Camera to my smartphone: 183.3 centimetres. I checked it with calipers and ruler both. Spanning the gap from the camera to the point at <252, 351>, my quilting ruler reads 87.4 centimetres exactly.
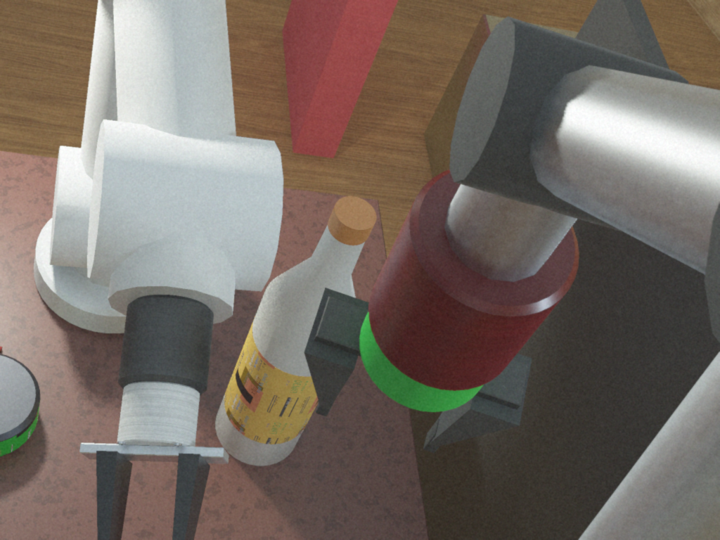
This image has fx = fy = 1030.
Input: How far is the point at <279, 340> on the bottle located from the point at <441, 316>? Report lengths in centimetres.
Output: A straight line from the point at <279, 340> on the bottle to the point at <441, 316> would be 40.1 cm long.
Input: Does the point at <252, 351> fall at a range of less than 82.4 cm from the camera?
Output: no
